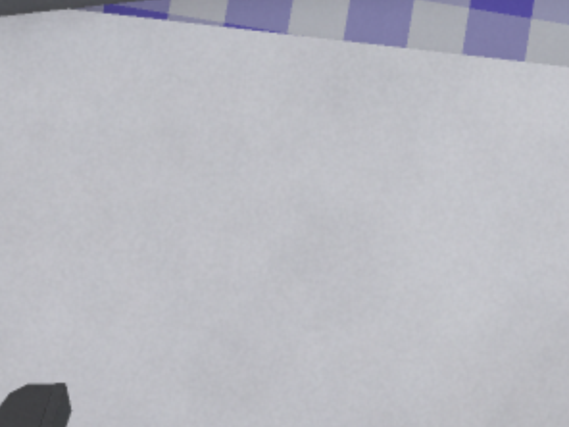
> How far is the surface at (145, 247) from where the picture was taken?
0.19 metres.
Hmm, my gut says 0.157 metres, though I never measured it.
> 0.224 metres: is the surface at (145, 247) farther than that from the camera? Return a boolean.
False
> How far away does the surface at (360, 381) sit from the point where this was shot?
0.186 metres.
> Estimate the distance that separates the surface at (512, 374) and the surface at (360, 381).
0.023 metres.
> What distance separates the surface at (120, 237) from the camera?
0.191 metres.
